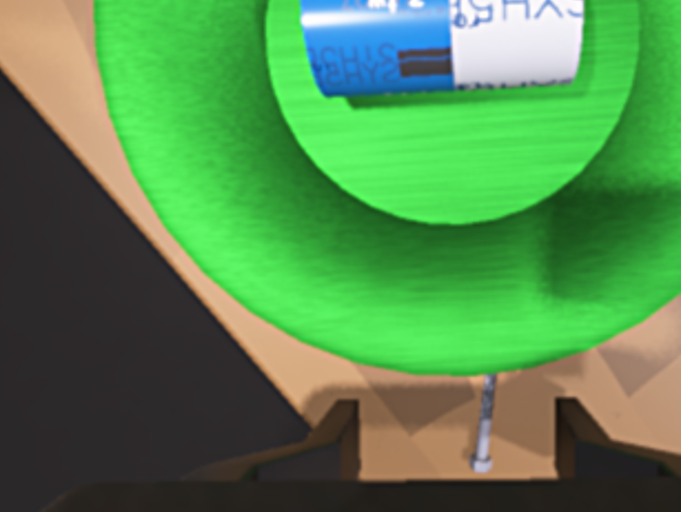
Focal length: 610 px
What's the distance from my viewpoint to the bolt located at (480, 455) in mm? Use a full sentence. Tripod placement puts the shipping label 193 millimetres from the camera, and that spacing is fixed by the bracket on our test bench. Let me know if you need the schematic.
The distance from the camera to the bolt located at (480, 455) is 140 millimetres.
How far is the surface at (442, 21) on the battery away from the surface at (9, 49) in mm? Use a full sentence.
The Euclidean distance from the surface at (442, 21) on the battery to the surface at (9, 49) measures 105 millimetres.
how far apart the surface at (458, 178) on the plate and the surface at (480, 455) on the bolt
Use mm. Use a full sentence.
From the surface at (458, 178) on the plate to the surface at (480, 455) on the bolt it is 65 millimetres.
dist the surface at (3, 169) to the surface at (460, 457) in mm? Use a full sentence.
The segment joining the surface at (3, 169) and the surface at (460, 457) has a length of 640 millimetres.
